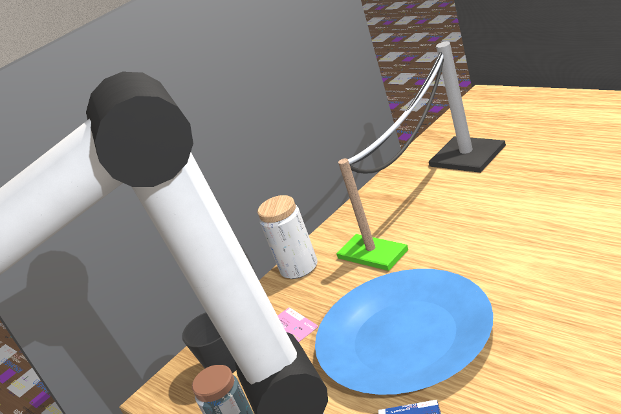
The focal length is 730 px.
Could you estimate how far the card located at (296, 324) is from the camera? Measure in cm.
About 119.3 centimeters.

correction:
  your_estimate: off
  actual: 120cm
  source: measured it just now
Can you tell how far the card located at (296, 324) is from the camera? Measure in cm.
You said it's 120 centimeters.

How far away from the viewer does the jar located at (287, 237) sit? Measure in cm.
It's 125.9 centimeters away.

